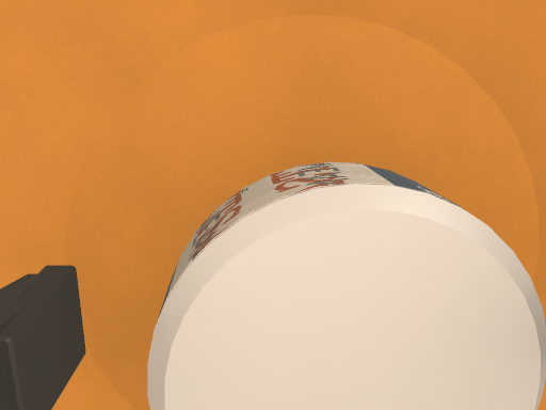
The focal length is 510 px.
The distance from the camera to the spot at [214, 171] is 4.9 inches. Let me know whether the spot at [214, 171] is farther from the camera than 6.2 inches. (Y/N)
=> N
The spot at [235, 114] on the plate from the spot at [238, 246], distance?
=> The spot at [235, 114] on the plate and the spot at [238, 246] are 1.6 inches apart.
